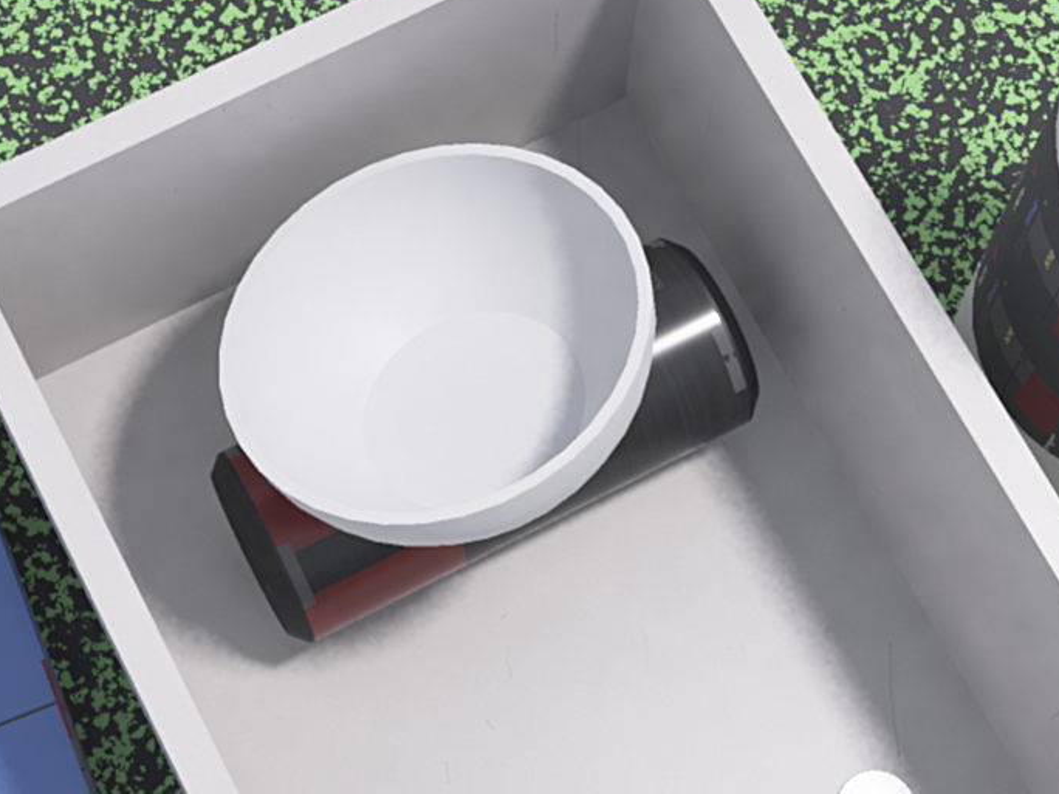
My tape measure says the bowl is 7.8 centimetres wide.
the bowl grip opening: 7.8 centimetres
